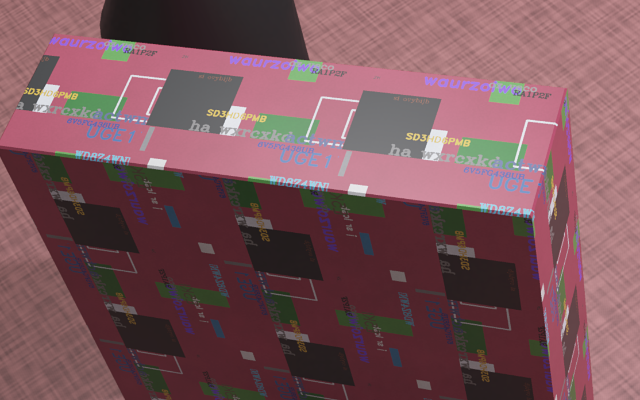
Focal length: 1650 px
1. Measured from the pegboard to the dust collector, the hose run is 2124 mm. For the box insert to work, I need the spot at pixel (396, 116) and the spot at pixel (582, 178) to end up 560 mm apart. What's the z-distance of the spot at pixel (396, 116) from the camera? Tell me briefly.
It's roughly 576 mm from the lens.
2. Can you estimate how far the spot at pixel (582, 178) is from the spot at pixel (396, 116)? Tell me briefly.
Around 381 mm.
